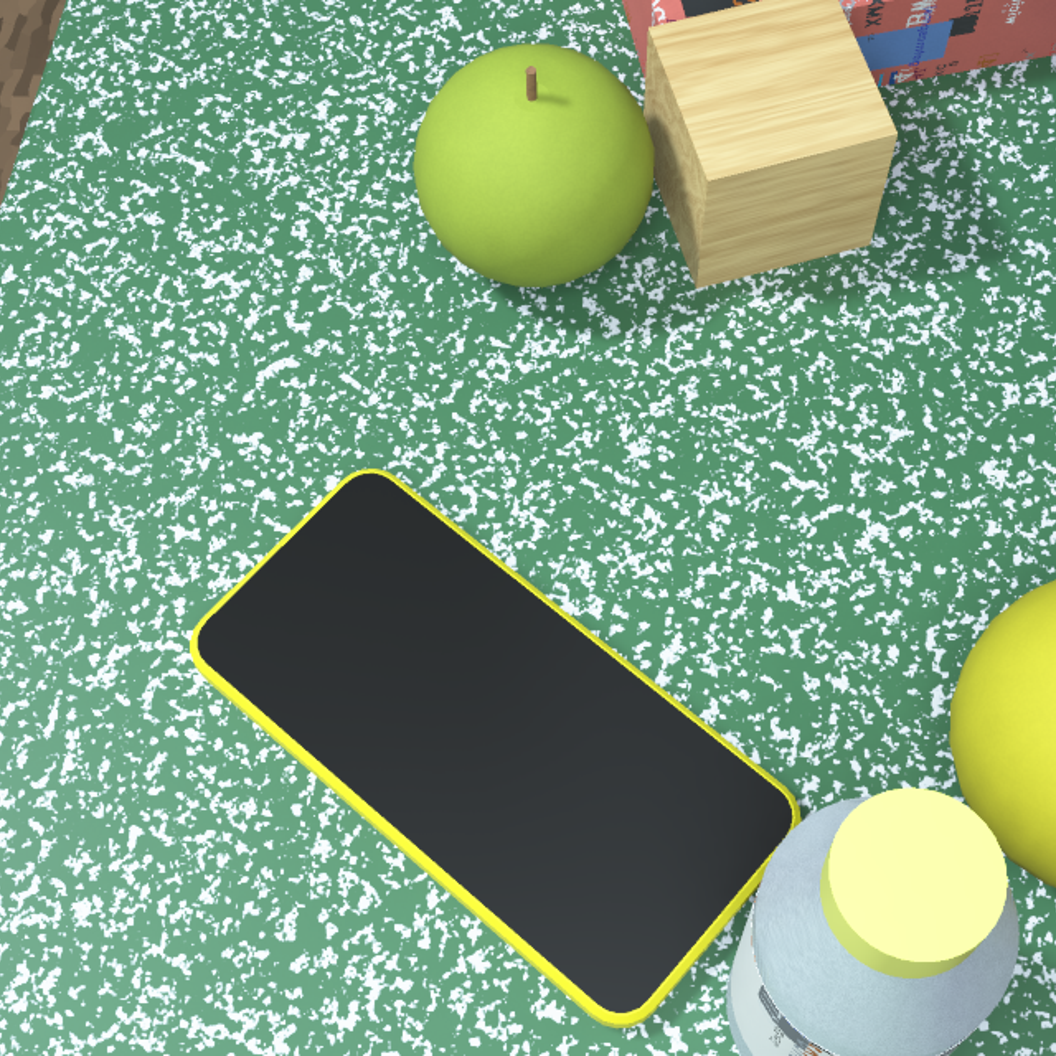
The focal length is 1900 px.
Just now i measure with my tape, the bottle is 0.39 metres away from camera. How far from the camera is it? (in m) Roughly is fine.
0.39 metres
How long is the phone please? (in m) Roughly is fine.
0.17 metres
